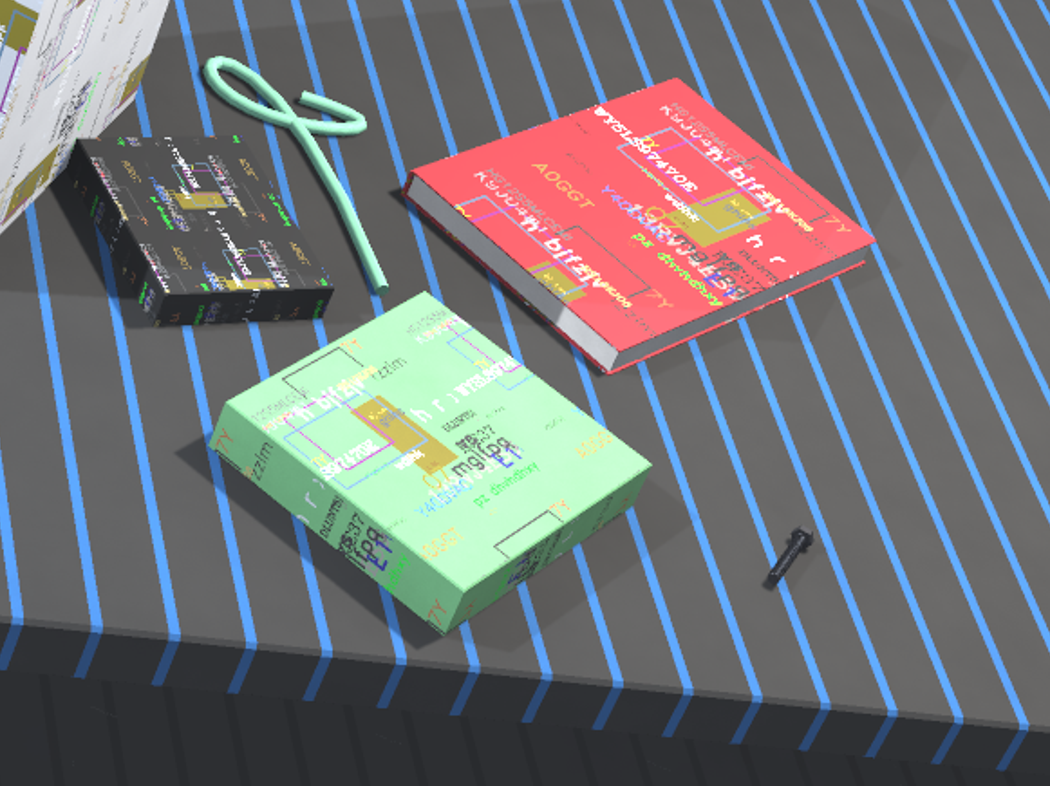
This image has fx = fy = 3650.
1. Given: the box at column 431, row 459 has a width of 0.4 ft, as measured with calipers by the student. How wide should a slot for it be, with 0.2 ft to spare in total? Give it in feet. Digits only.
0.6
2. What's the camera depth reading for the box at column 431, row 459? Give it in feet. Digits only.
4.5
